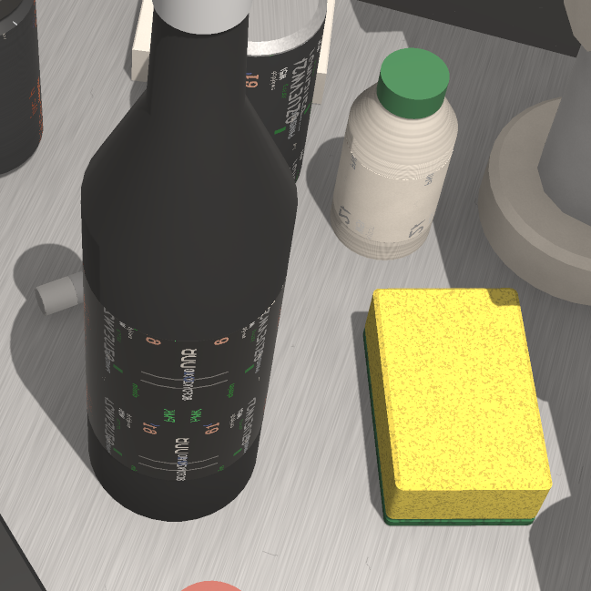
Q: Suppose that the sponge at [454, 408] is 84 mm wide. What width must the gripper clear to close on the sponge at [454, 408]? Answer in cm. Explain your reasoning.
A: Physical size ≈ 8.4 cm, as given
So the width is 8.4 cm.
